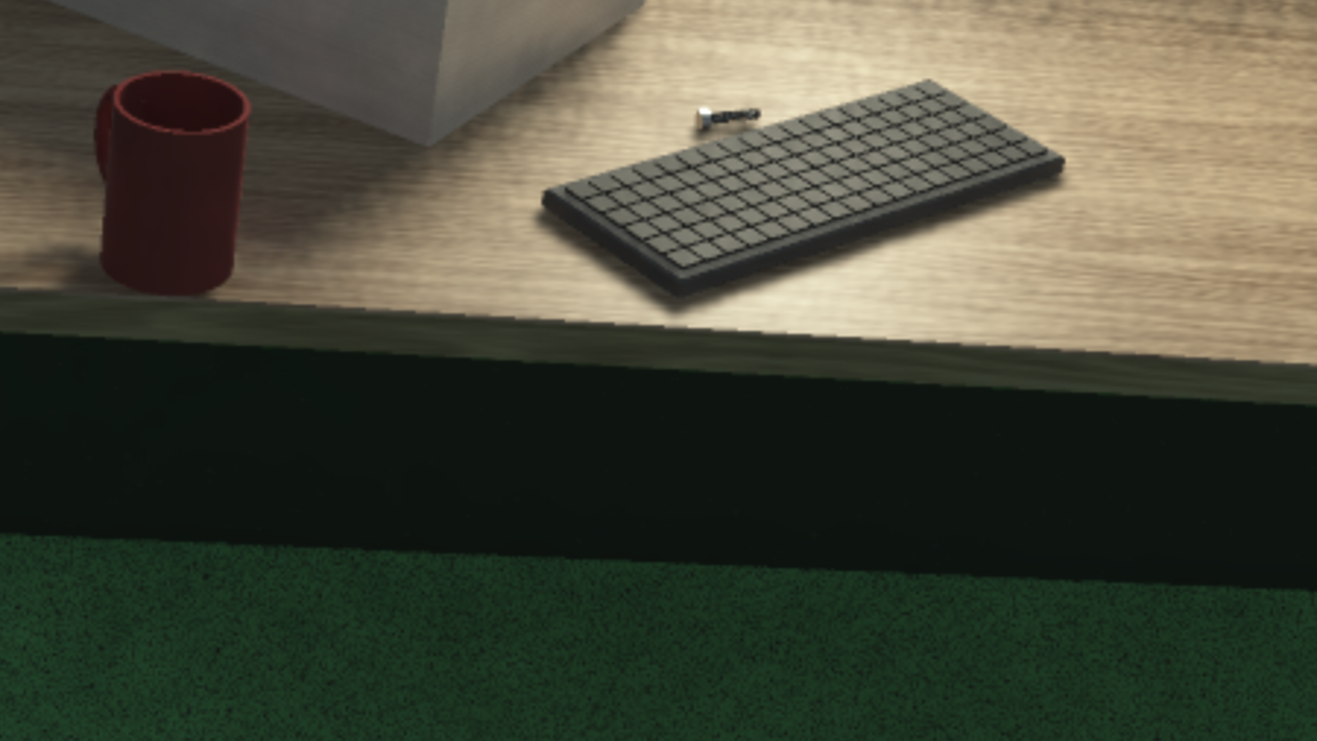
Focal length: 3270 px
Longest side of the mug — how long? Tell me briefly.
Maybe 0.13 metres.
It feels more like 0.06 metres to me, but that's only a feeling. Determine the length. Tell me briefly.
It's about 0.13 metres long.
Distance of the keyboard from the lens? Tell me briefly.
It's roughly 2.11 metres from the lens.
